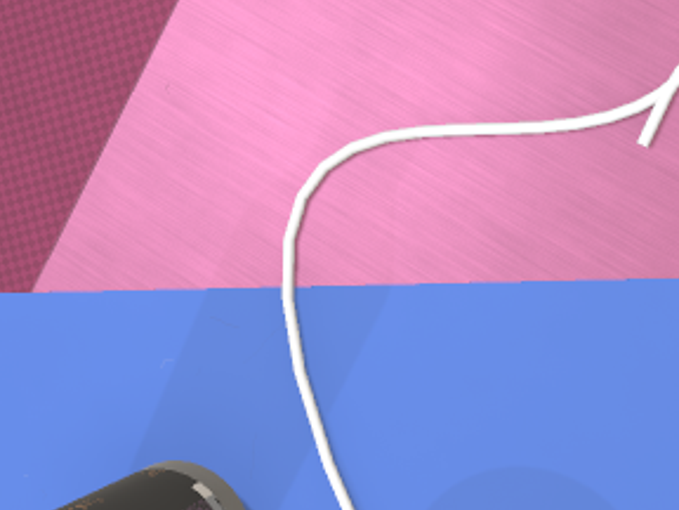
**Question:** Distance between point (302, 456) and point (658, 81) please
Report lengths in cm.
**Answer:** 17.5

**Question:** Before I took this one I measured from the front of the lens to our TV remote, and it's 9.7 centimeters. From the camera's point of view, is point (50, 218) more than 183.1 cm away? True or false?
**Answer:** false

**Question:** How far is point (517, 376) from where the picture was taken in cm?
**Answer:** 38.7

